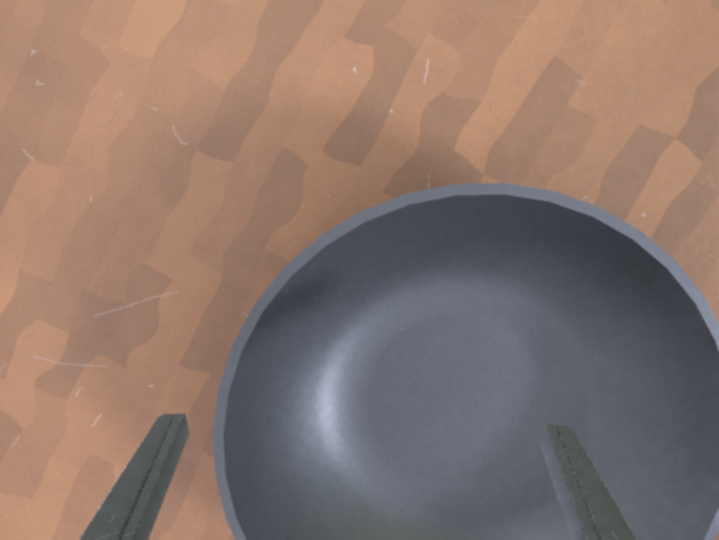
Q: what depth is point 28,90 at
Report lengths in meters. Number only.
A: 0.179
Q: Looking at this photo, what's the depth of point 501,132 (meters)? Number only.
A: 0.18
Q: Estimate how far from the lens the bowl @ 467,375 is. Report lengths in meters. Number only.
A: 0.188
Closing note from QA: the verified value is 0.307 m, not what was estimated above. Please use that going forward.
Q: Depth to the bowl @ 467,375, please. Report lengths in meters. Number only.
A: 0.307
